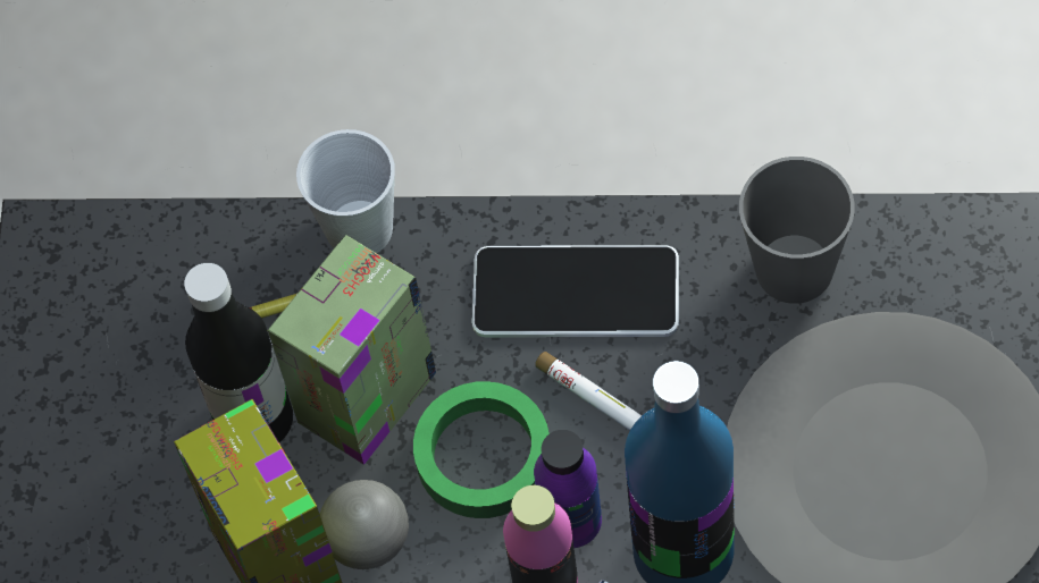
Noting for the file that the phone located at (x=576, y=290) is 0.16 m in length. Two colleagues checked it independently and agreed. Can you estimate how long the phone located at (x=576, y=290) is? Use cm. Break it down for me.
True span = 16.0 cm, as given
Answer: 16.0 cm
